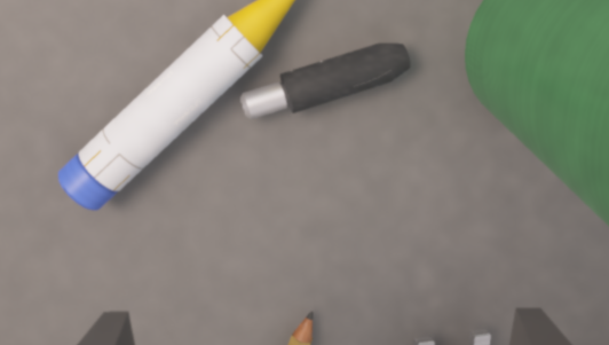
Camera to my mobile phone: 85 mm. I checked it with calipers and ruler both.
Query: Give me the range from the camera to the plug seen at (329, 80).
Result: The distance from the camera to the plug seen at (329, 80) is 210 mm.
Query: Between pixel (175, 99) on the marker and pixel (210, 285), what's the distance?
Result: Going straight from pixel (175, 99) on the marker to pixel (210, 285) covers 74 mm.
